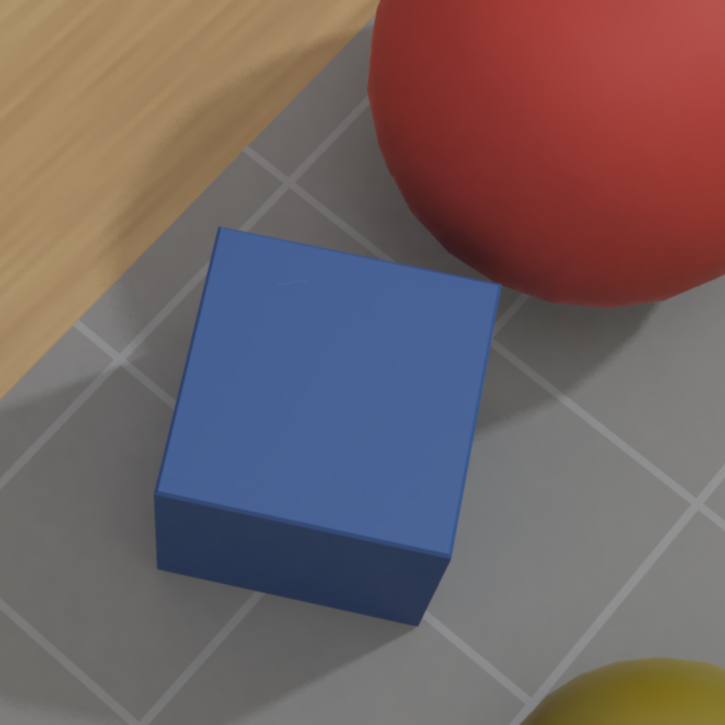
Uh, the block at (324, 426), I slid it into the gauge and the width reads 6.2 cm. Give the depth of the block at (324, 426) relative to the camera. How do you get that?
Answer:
Physical size ≈ 6.2 cm (as stated)
Endpoints: (177, 397), (469, 457)
Size in pixels = sqrt((469 - 177)^2 + (457 - 397)^2) = 298 px
Focal length ≈ 1980 px
Distance from the camera = focal length * physical size / size in pixels = 1980 * 6.2 / 298 = 41.2 cm
